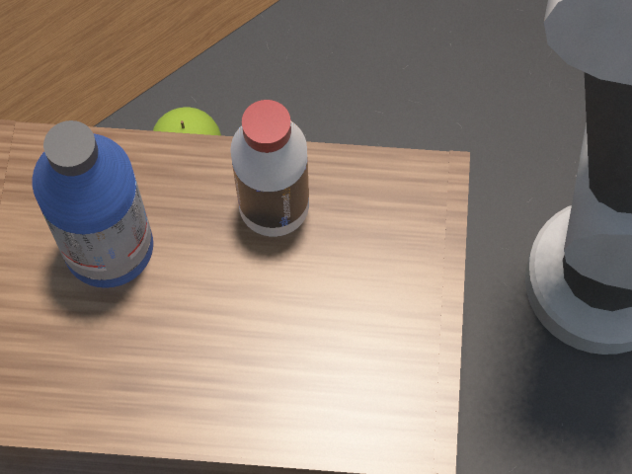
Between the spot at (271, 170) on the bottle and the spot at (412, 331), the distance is 151 millimeters.
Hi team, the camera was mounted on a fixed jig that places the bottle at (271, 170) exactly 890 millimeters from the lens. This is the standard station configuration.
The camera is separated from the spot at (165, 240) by 976 millimeters.
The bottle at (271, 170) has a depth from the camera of 890 millimeters.
